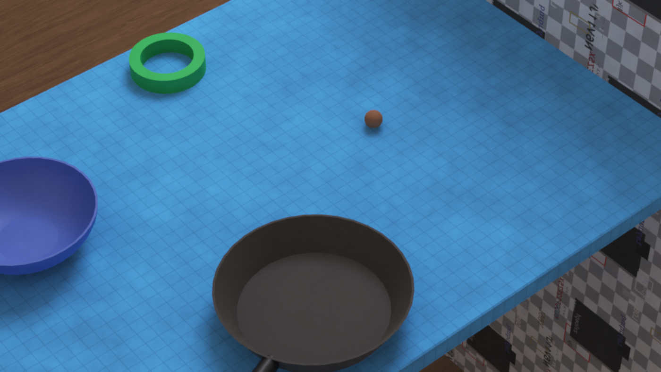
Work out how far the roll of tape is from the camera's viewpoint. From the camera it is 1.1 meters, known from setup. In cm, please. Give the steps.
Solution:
Distance ~ 110.0 cm (your figure)
Answer: 110.0 cm
